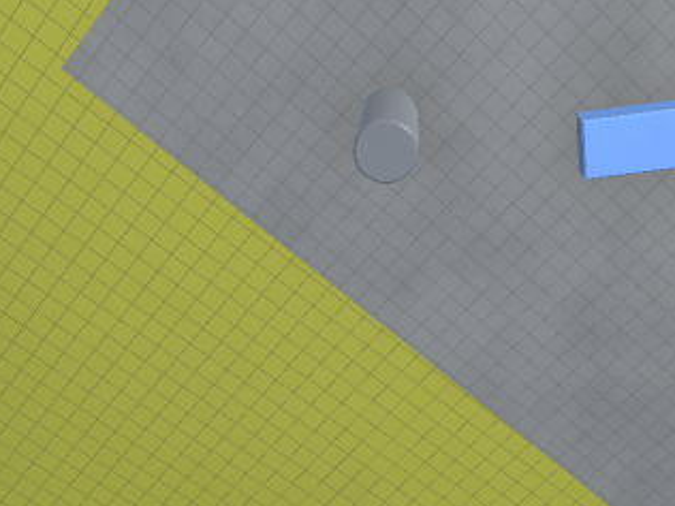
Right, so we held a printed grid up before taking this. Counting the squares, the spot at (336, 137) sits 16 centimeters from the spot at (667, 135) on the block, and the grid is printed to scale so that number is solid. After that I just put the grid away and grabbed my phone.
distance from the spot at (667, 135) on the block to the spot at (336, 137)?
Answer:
16 centimeters
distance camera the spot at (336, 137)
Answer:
46.6 centimeters
